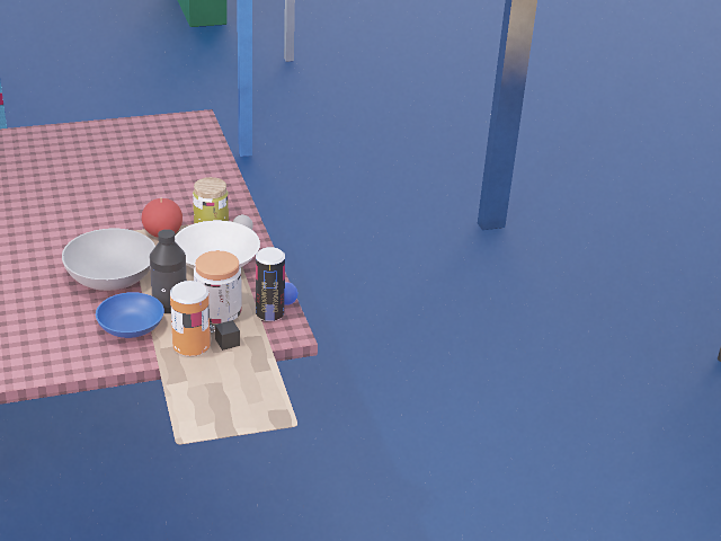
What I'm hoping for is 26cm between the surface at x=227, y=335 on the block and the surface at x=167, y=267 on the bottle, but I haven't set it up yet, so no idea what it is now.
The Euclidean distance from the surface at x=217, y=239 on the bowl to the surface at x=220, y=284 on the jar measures 28cm.
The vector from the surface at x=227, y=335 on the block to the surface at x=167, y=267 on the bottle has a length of 17cm.
